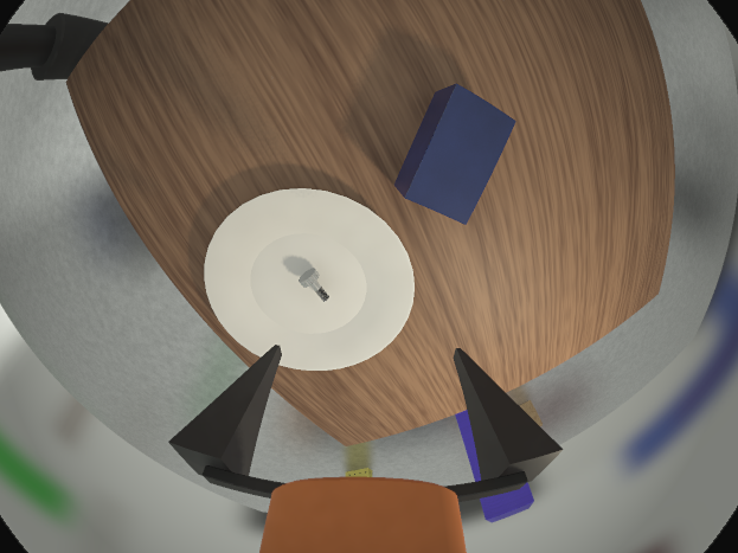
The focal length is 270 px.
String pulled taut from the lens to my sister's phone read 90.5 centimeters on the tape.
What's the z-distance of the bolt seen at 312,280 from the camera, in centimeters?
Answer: 23.6
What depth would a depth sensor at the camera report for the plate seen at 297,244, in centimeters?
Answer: 23.7
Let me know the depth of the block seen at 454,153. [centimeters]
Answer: 16.4
